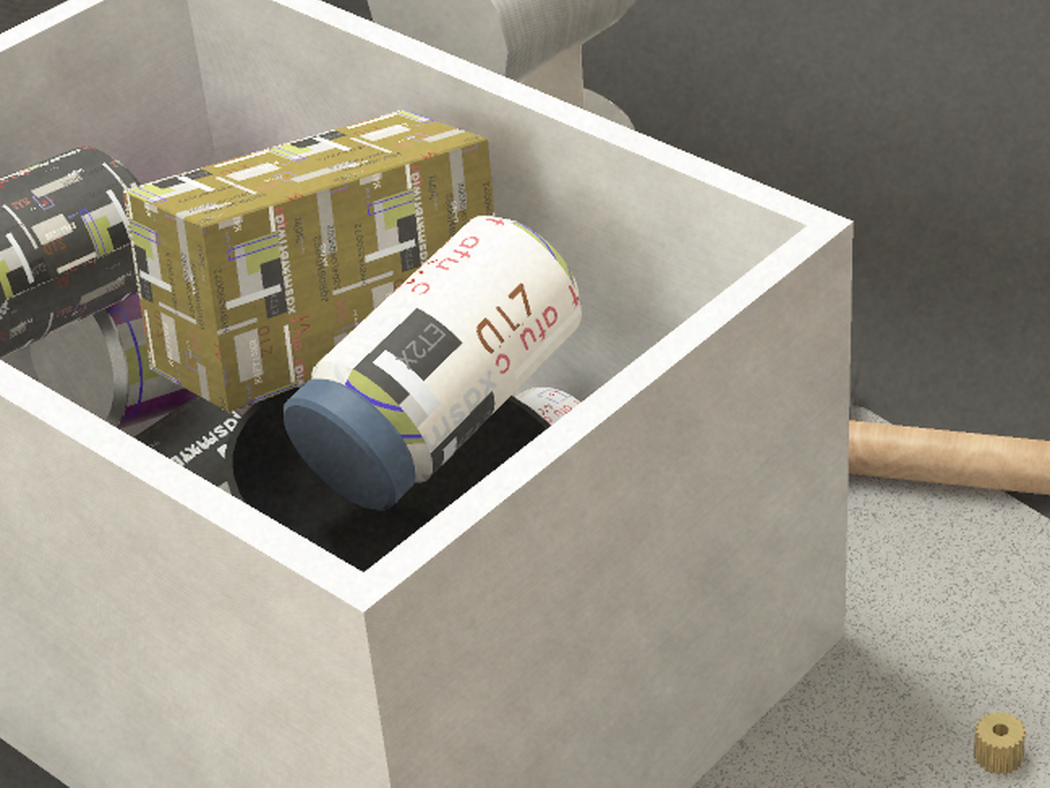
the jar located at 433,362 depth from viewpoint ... 830 millimetres
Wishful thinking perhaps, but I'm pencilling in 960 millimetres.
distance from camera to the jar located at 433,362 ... 830 millimetres
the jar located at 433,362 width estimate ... 59 millimetres
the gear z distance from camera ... 911 millimetres
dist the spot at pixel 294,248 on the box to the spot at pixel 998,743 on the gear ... 344 millimetres
